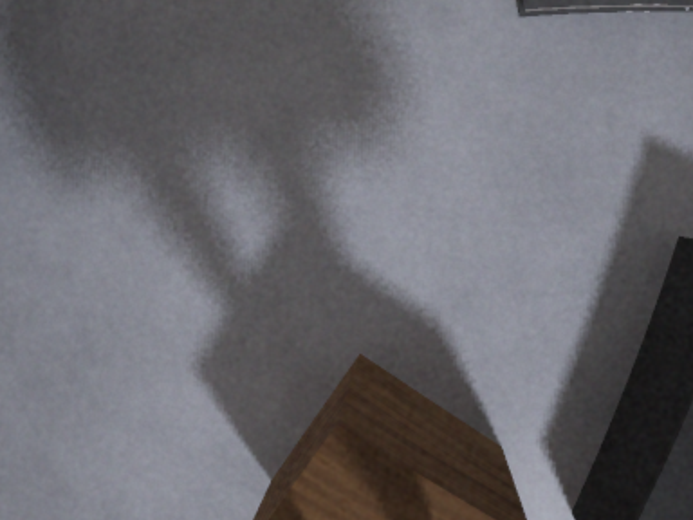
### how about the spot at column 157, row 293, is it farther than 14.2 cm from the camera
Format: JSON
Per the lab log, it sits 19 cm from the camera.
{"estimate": true}

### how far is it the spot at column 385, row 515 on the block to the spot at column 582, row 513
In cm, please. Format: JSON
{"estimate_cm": 8.9}

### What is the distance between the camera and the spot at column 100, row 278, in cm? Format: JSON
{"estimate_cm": 19.2}

